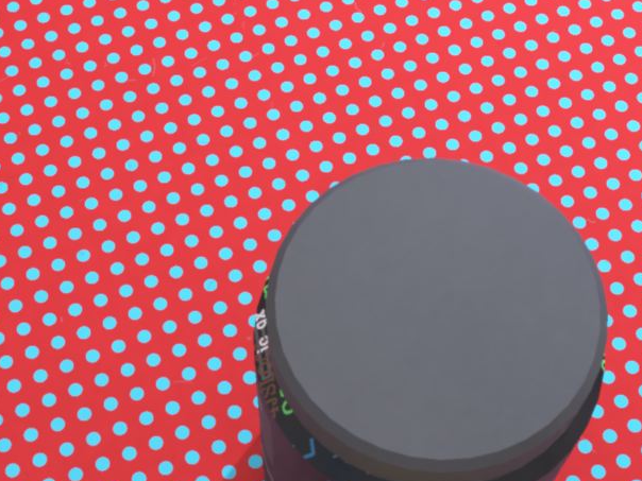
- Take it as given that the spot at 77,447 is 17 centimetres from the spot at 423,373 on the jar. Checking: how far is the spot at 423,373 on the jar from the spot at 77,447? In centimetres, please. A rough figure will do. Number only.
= 17
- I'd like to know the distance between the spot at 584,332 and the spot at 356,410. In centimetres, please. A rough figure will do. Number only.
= 6
